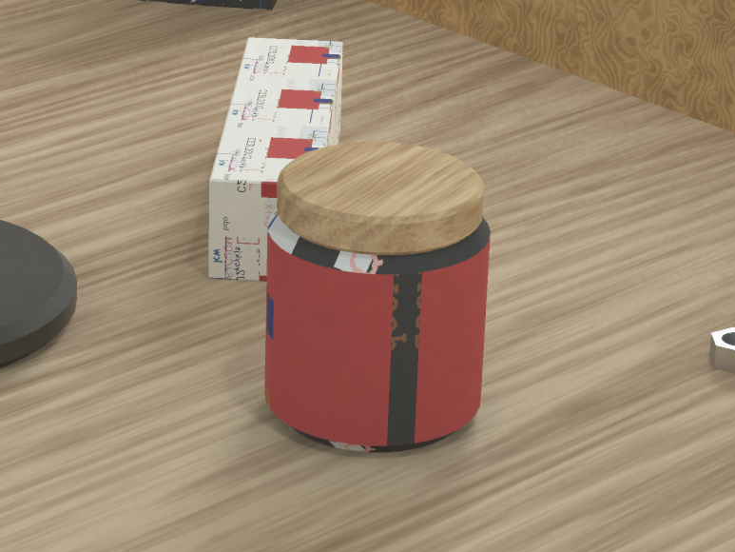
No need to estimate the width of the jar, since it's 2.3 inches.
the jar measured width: 2.3 inches
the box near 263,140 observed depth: 31.8 inches
